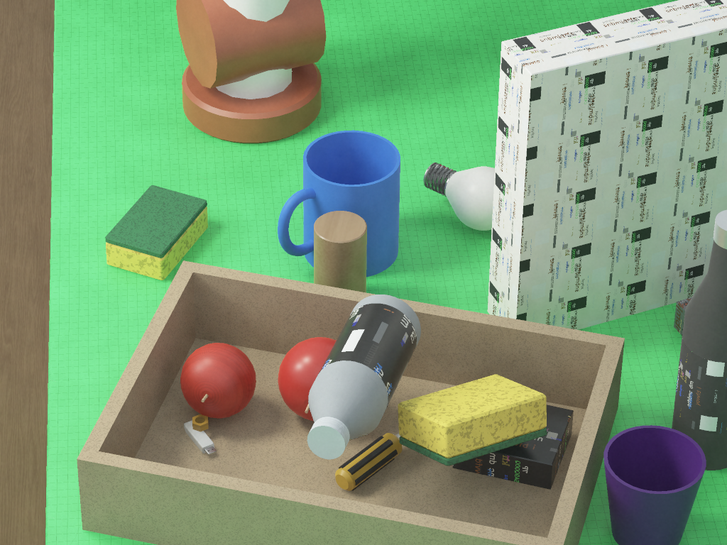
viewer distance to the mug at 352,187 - 2.2 m
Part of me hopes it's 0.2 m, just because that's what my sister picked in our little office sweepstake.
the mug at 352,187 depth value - 2.2 m
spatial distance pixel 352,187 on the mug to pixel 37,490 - 1.2 m
